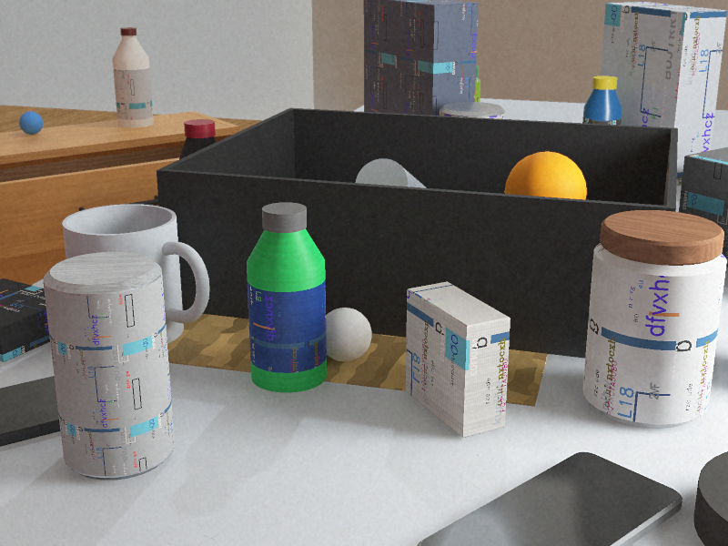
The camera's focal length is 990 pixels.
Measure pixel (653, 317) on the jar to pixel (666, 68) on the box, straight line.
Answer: 26.7 inches or so.
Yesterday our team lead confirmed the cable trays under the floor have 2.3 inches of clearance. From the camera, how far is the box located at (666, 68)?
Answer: It's roughly 47.2 inches from the lens.
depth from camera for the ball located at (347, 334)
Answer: Somewhere near 28.1 inches.
